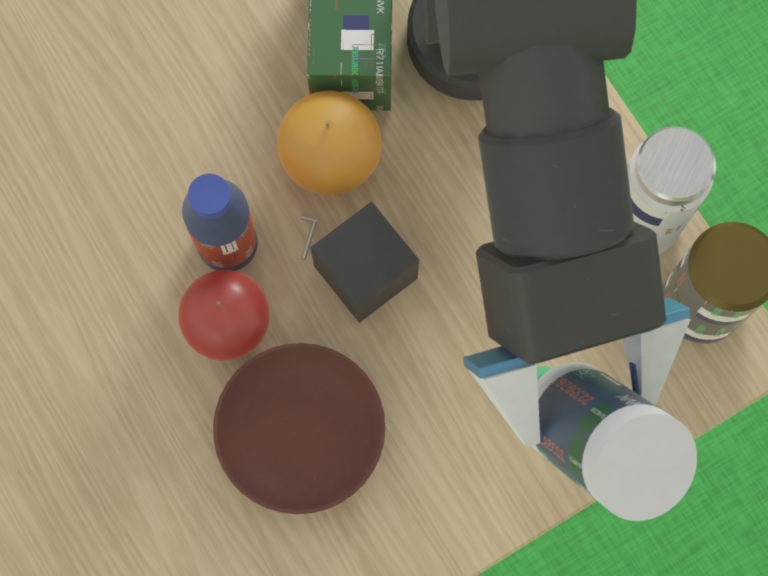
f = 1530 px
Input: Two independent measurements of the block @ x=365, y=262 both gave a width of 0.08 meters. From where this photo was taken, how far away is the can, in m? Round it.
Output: 1.28 meters
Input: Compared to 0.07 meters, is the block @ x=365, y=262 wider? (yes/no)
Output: yes
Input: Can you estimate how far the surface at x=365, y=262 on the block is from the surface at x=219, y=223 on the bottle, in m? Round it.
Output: 0.14 meters
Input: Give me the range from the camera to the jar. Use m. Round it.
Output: 1.26 meters
